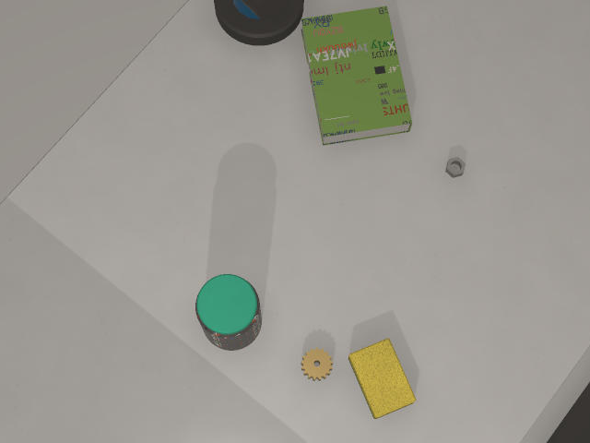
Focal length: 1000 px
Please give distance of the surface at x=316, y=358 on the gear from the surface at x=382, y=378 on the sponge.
roughly 0.1 m

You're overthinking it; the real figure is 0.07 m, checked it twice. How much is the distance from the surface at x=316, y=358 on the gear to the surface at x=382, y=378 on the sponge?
0.07 m

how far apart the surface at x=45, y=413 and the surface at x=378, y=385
roughly 0.34 m

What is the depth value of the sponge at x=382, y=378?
roughly 1.02 m

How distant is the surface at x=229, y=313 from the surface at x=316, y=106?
roughly 0.28 m

